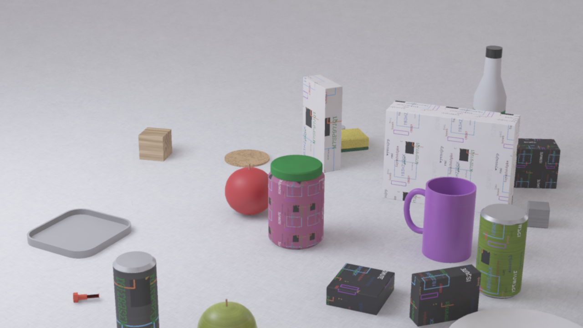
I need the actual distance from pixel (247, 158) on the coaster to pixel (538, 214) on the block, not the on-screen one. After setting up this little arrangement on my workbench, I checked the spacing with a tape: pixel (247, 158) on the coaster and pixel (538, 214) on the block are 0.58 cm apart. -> I think there's been a mix-up: it looks like 0.58 meters, not 0.58 cm.
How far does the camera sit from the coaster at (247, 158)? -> about 1.89 meters
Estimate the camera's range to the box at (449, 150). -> about 1.65 meters
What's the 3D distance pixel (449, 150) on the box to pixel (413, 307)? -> about 0.41 meters
